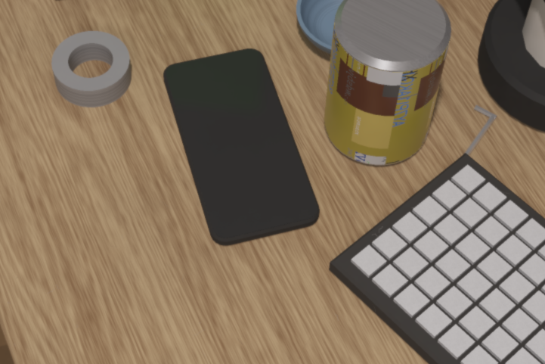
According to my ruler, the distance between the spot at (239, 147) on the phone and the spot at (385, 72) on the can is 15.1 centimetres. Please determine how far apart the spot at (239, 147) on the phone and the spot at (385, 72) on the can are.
15.1 centimetres

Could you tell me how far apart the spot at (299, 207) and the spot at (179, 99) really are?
14.1 centimetres

